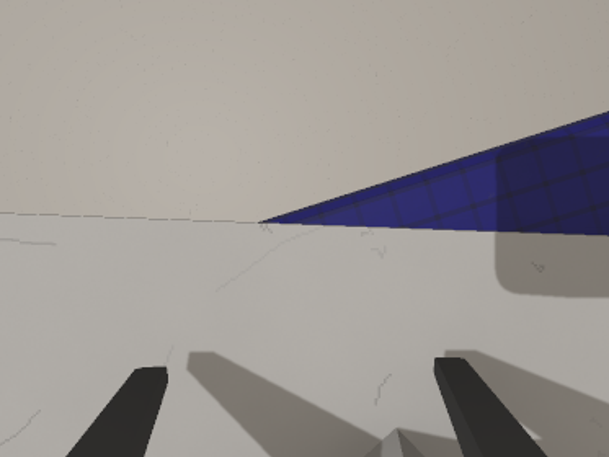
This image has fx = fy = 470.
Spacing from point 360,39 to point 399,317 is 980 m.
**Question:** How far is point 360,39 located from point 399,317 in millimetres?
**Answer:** Roughly 980 millimeters. The 980 m figure must have the wrong number or unit.

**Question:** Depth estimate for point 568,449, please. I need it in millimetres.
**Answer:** ~123 millimeters

